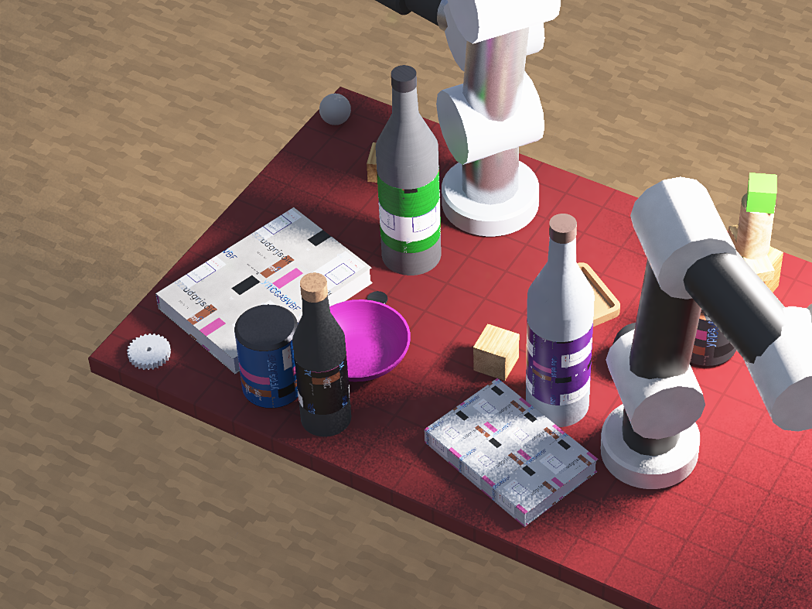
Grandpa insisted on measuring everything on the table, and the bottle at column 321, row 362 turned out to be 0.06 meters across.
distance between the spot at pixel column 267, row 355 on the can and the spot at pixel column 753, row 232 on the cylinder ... 0.61 meters.
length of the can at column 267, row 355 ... 0.13 meters.
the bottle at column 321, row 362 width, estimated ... 0.06 meters.
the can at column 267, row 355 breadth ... 0.07 meters.
